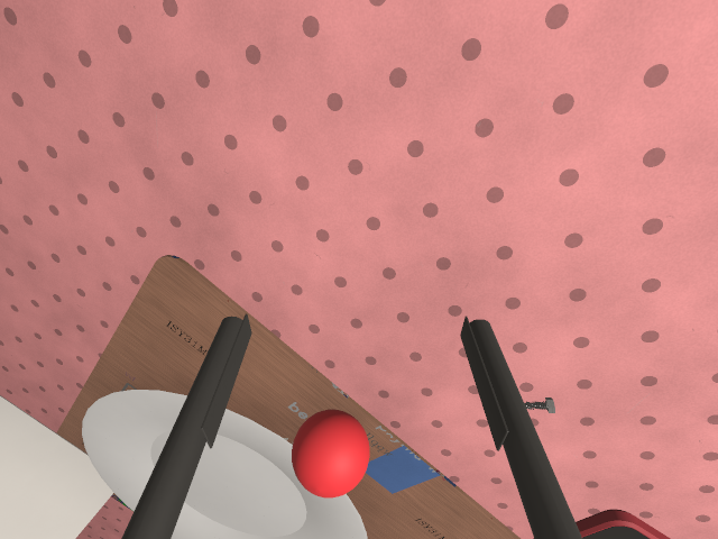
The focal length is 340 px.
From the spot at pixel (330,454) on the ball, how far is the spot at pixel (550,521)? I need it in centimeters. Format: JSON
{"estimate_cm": 12.1}
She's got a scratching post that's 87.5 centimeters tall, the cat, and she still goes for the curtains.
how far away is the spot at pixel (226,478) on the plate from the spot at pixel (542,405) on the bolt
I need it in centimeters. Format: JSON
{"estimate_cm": 24}
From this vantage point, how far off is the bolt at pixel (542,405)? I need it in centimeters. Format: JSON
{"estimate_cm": 16.3}
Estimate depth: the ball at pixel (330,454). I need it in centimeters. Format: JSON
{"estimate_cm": 16.9}
